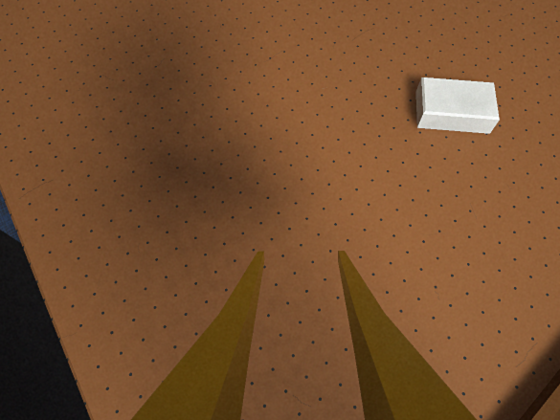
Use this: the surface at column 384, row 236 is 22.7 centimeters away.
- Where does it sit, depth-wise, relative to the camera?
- 22.7 centimeters
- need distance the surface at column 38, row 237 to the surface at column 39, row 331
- 57.1 centimeters
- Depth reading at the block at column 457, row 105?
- 24.7 centimeters
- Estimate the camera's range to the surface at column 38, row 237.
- 23.3 centimeters
